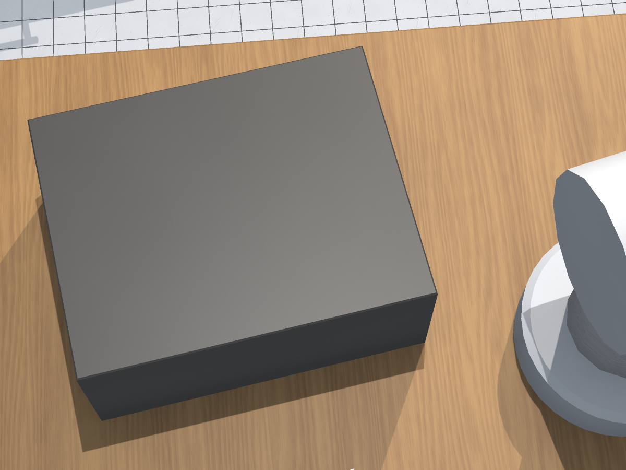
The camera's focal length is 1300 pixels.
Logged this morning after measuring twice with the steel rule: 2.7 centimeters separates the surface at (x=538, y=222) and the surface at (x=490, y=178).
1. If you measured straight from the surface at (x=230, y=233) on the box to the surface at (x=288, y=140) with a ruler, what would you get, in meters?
I get 0.042 m.
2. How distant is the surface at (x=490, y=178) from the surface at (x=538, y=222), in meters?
That's given as 0.027 m.
